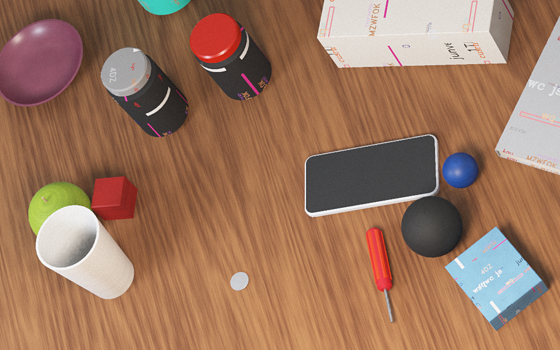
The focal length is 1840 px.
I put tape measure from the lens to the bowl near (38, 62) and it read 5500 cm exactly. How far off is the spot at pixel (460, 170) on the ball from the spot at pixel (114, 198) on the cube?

42 cm

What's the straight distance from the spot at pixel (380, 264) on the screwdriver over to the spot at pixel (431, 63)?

26 cm

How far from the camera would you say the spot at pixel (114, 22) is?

233 cm

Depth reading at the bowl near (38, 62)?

5500 cm can't be right. It looks like about 235 cm.

